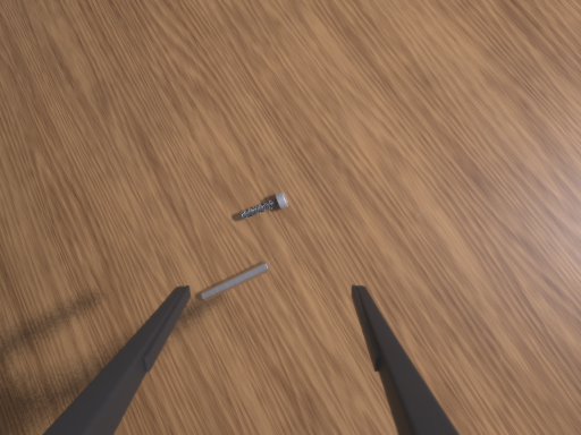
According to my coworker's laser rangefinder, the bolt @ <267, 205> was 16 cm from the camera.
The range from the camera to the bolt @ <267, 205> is 16 cm.
